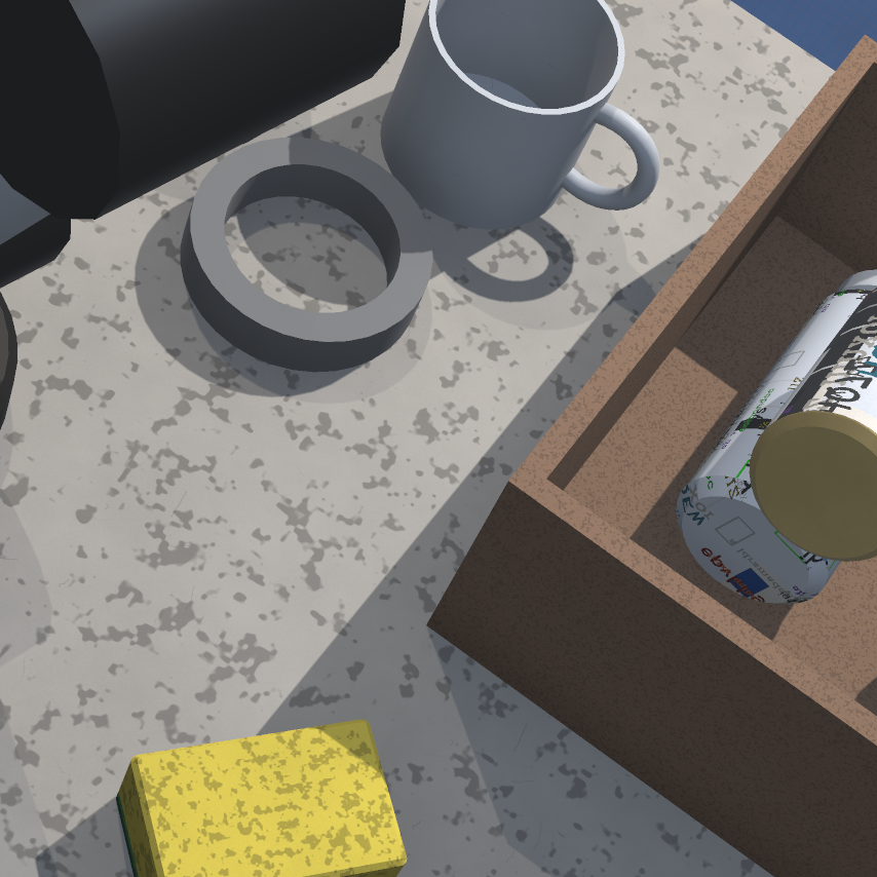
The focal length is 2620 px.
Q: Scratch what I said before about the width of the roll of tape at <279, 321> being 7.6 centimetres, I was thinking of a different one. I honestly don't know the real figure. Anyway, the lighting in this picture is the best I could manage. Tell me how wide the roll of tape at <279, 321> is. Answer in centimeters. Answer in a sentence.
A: The physical width of the roll of tape at <279, 321> comes out to 10.3 centimetres.
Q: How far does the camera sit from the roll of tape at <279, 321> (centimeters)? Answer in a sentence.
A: The range from the camera to the roll of tape at <279, 321> is 108.5 centimetres.
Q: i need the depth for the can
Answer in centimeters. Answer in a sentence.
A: The can has a depth from the camera of 98.2 centimetres.
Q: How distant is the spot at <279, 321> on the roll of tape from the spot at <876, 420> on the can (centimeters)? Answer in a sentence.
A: Between the spot at <876, 420> on the can and the spot at <279, 321> on the roll of tape, the distance is 26.3 centimetres.
